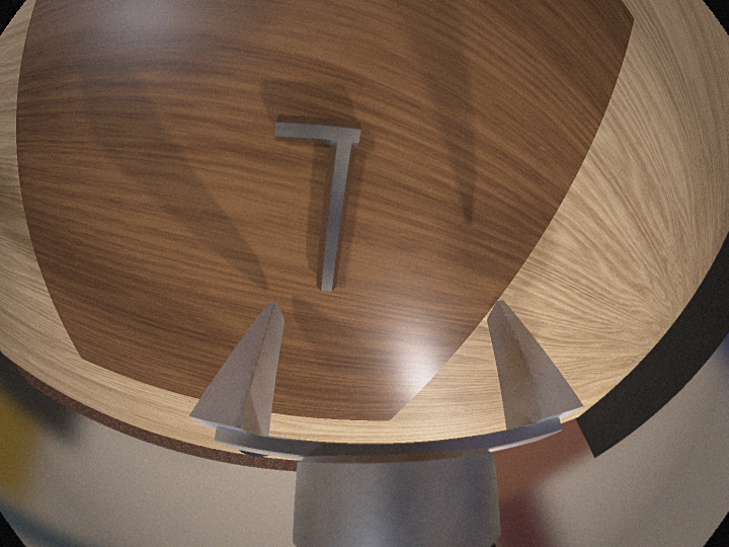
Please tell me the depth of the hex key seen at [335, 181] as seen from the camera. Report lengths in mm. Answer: 92 mm
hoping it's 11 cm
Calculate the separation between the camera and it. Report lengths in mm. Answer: 92 mm
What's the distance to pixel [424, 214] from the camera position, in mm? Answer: 114 mm
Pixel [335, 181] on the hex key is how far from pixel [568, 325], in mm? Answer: 235 mm
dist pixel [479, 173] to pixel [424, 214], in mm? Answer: 31 mm
